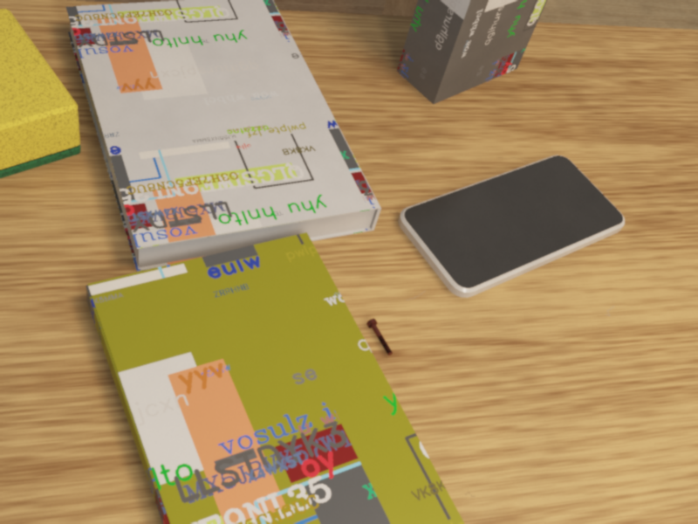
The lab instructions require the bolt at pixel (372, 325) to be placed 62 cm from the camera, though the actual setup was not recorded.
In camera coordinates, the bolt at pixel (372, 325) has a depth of 44.7 cm.
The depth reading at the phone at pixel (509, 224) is 51.1 cm.
